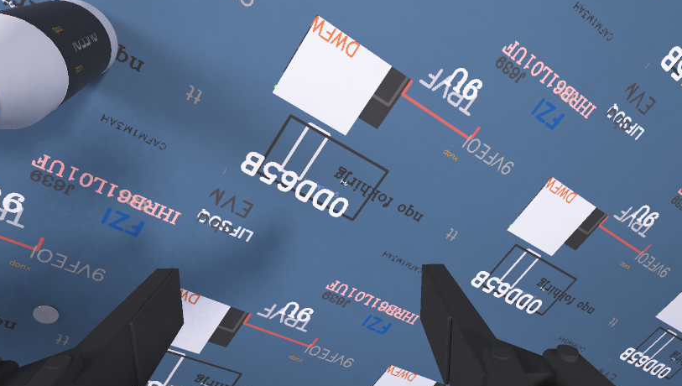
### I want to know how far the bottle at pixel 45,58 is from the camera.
About 7.6 inches

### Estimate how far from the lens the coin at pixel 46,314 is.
About 14.5 inches

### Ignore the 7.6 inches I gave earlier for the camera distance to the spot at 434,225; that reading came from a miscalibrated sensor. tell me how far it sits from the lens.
About 15.5 inches

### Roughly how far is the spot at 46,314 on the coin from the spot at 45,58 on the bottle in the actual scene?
About 10.1 inches

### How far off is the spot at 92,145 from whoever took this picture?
About 12.4 inches

